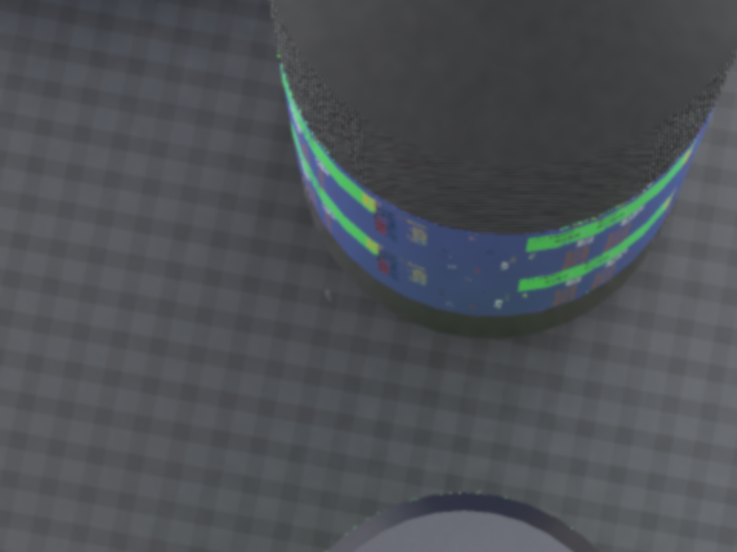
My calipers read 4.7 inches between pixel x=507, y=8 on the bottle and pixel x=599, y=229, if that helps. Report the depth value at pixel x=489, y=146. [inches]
21.2 inches.
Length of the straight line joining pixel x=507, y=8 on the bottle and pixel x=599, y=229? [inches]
4.7 inches.
